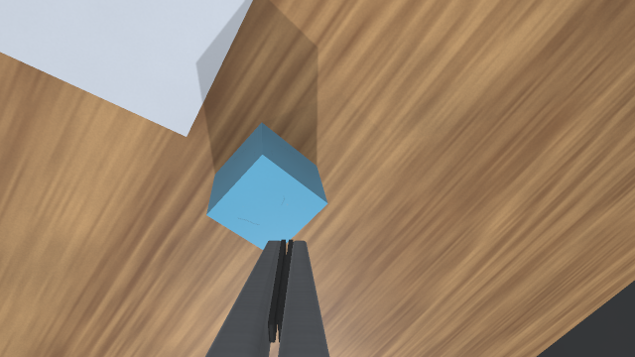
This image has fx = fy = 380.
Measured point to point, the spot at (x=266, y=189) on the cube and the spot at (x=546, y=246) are 160 millimeters apart.
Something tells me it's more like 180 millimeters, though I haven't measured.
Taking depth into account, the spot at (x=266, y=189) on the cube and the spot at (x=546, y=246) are 160 millimeters apart.
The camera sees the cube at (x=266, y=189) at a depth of 130 millimeters.
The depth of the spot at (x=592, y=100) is 165 millimeters.
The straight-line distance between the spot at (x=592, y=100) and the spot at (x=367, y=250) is 119 millimeters.
